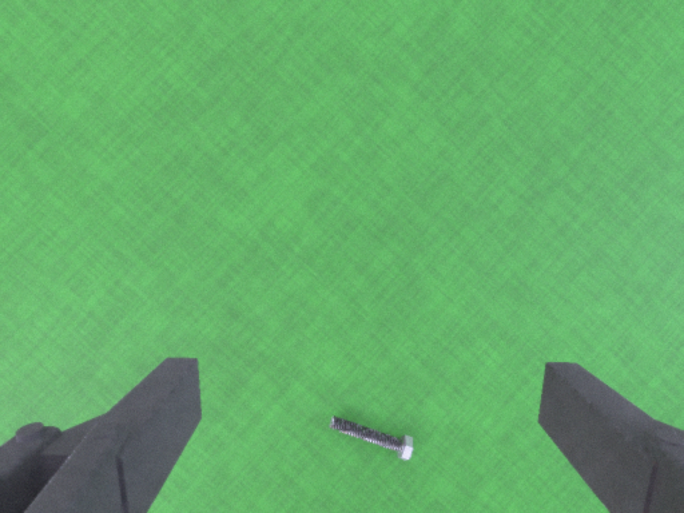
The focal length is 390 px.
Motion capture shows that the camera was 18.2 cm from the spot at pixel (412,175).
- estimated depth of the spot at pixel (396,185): 18.2 cm
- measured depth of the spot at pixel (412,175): 18.2 cm
